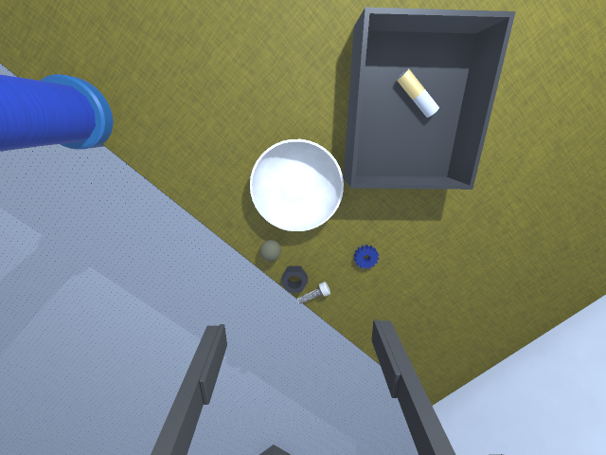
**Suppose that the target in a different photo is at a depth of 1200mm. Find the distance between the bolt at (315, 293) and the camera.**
It's 466mm away.

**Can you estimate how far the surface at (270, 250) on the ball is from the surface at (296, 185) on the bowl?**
That's roughly 106mm.

